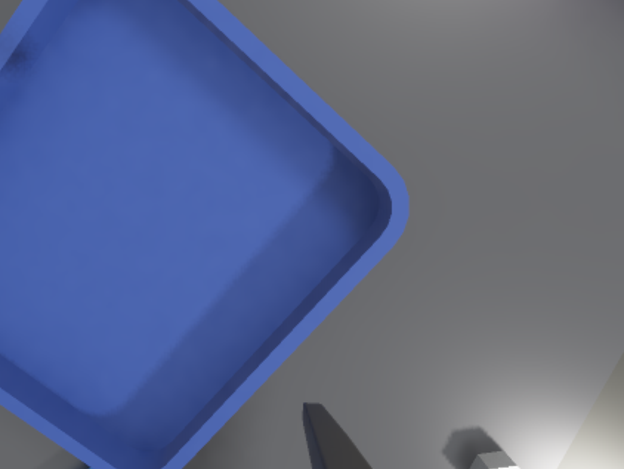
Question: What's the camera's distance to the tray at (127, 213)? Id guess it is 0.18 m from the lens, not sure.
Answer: 0.16 m.

